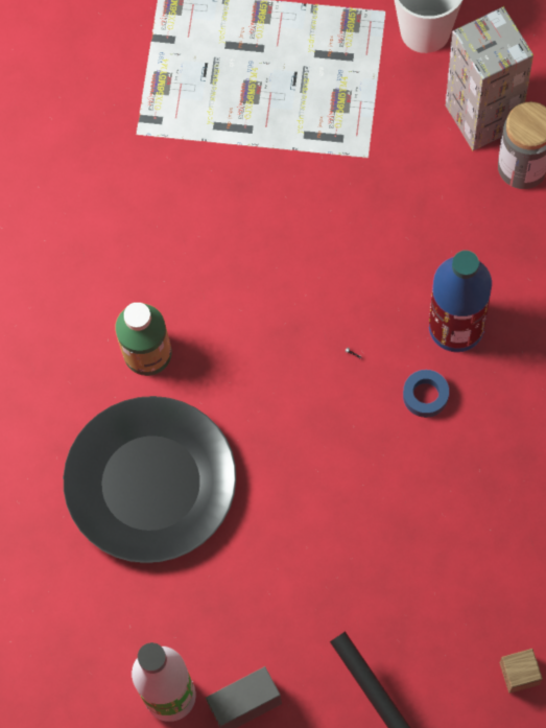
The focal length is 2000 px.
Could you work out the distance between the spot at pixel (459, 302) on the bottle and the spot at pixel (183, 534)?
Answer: 1.4 feet
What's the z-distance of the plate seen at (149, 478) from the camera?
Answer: 7.9 feet
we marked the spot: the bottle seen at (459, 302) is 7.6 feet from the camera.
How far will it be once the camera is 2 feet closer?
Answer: 5.6 feet
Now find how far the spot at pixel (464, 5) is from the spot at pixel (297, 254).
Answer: 1.3 feet
